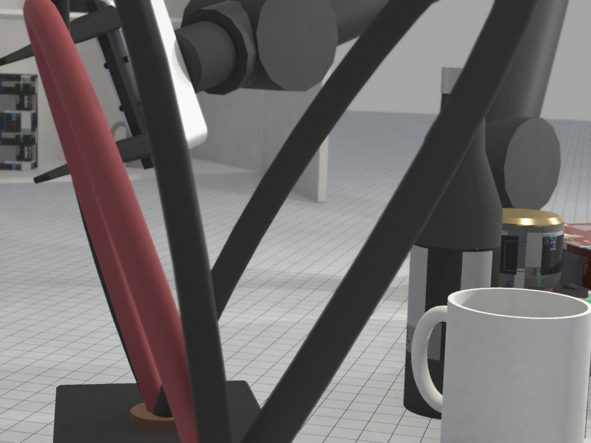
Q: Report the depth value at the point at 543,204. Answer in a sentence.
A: Its depth is about 43.7 inches.
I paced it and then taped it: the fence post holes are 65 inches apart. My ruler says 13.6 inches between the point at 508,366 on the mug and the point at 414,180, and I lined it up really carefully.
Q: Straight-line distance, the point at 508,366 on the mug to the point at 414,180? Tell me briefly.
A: According to the information above, 13.6 inches.
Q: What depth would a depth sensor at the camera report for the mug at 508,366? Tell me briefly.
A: 25.8 inches from the camera.
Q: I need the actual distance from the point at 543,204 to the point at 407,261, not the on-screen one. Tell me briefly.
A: Straight line: 10.7 inches.
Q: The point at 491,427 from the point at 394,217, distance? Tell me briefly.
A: Straight line: 14.3 inches.
